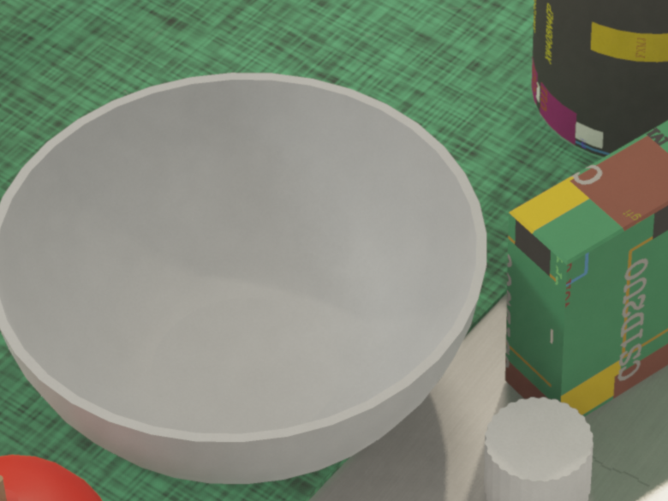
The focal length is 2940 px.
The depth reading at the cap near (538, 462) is 0.861m.
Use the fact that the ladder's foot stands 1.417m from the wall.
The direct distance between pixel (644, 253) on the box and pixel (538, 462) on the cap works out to 0.069m.
